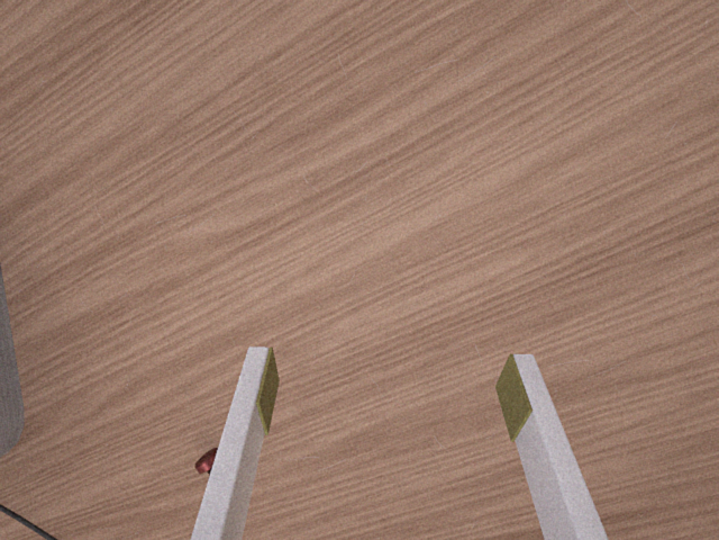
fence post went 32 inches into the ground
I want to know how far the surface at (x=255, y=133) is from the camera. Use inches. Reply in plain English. 7.4 inches from the camera.
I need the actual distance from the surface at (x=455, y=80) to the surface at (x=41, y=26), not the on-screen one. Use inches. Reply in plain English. Approximately 8.4 inches.
